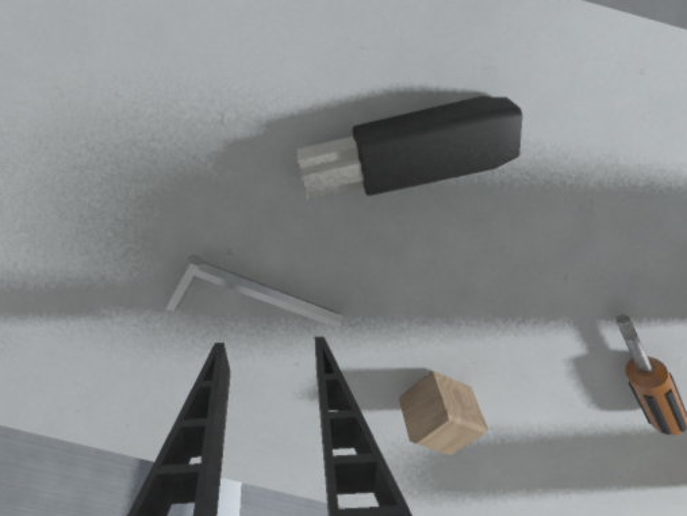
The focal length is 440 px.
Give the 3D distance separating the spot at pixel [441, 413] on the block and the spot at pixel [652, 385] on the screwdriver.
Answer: 8.1 cm.
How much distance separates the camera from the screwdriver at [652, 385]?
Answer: 18.3 cm.
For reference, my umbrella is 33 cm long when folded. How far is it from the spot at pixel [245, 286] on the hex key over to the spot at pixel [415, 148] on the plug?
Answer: 6.8 cm.
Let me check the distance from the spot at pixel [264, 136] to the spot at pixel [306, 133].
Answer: 1.1 cm.
